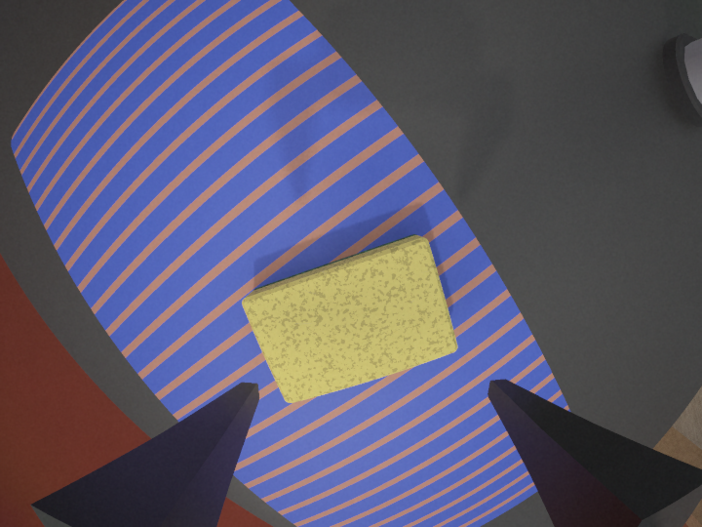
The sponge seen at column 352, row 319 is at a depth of 18.1 cm.
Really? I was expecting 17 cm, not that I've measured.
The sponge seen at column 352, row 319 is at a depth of 18.1 cm.
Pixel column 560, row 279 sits 20.6 cm from the camera.
